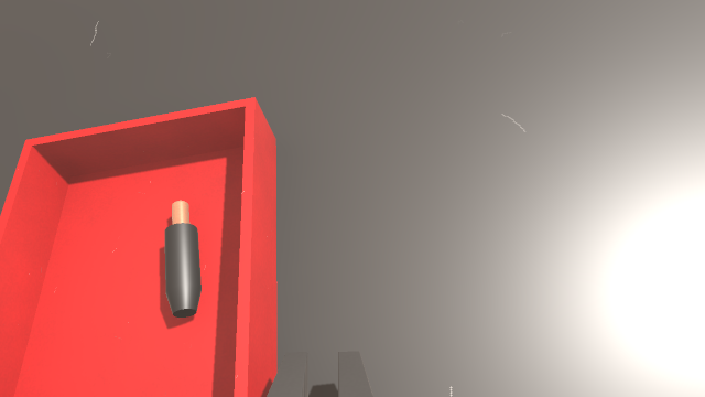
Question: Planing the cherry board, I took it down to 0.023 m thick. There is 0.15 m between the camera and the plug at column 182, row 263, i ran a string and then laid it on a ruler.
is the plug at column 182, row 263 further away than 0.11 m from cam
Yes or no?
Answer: Yes

